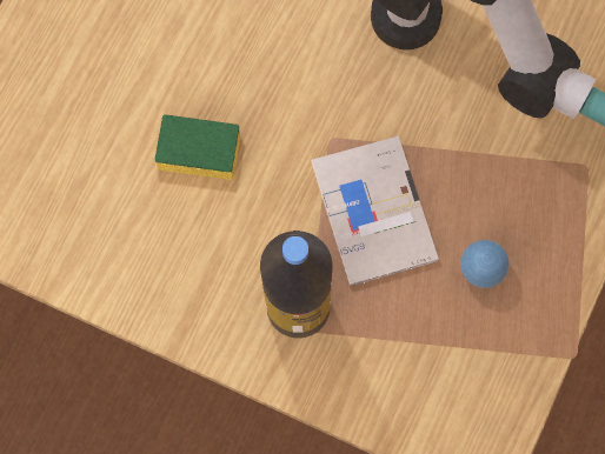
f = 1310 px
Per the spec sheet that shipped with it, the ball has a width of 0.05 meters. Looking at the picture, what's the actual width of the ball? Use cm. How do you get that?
Actual span ≈ 5.0 cm (your figure)
There's nothing to calculate: the width is 5.0 cm.
